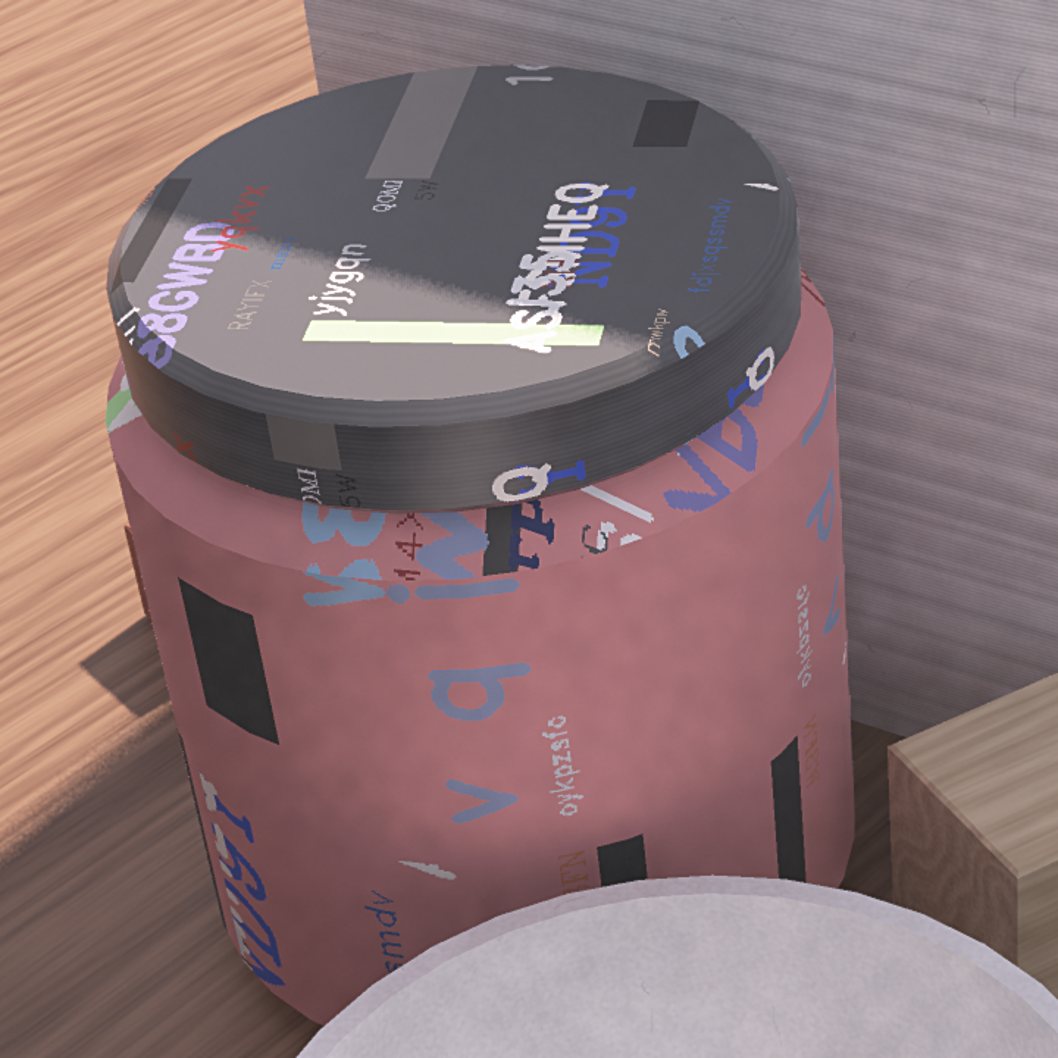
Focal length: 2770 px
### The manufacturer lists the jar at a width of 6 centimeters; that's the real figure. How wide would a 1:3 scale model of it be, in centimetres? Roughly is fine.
2 centimeters.

